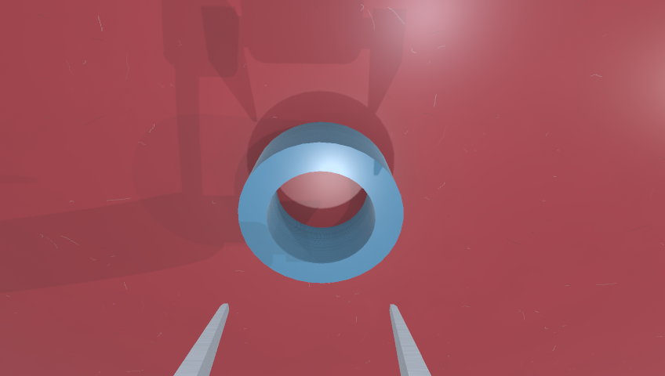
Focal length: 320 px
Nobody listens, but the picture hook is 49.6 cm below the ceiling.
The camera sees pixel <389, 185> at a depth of 20.9 cm.
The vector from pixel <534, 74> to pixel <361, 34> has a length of 12.7 cm.
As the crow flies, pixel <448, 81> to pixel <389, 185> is 8.9 cm.
